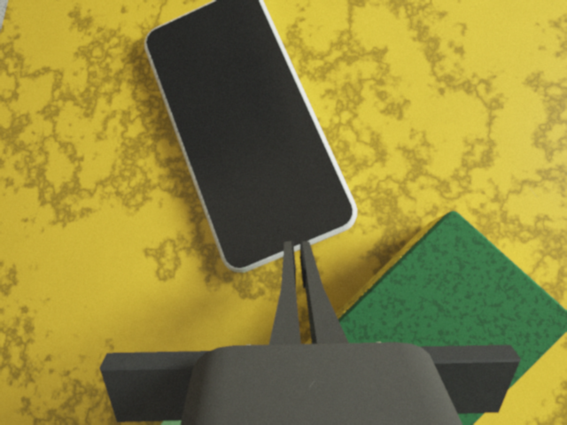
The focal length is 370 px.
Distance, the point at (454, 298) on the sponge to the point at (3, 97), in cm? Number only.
27.3
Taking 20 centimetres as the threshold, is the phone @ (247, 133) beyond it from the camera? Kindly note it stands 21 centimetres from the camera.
Yes
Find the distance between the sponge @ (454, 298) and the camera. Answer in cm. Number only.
15.5
